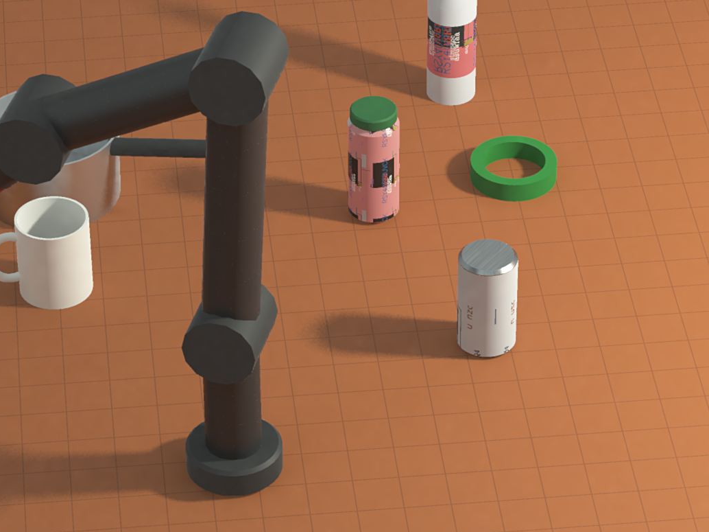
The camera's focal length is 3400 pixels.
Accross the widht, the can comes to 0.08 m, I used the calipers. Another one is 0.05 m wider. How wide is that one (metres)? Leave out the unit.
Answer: 0.13
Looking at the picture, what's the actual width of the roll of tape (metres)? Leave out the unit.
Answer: 0.13
